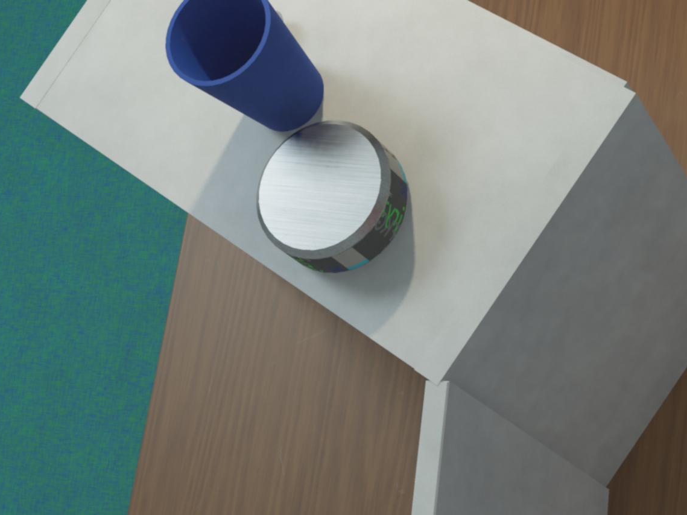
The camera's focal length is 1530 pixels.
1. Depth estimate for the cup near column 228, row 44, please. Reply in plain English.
The depth is 91.9 cm.
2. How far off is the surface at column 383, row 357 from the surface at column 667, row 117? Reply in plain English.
I get 29.7 cm.
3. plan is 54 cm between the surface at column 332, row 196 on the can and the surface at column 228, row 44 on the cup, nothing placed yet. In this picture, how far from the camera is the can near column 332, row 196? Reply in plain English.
The depth is 86.8 cm.
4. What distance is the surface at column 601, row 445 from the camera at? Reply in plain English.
I'd estimate 108.4 cm.
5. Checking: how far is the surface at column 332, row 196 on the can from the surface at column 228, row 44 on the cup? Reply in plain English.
~12.4 cm
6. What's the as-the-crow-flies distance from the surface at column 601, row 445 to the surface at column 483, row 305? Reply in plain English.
Somewhere around 28.1 cm.
